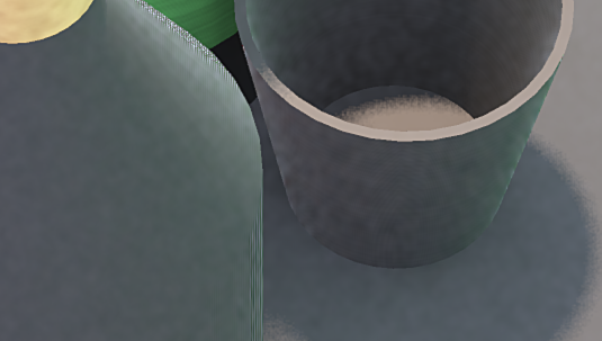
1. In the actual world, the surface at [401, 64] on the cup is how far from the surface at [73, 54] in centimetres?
34.4 cm
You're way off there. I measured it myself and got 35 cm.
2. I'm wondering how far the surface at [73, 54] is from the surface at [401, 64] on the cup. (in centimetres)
35 cm
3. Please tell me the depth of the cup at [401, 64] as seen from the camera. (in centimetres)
94.4 cm
